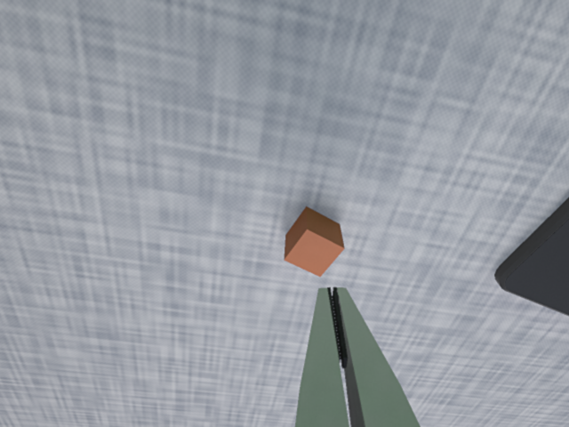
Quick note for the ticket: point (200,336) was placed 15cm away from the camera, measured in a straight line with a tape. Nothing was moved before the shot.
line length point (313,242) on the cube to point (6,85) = 9.8cm
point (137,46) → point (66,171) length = 4.8cm
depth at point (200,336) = 15cm
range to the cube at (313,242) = 10.1cm
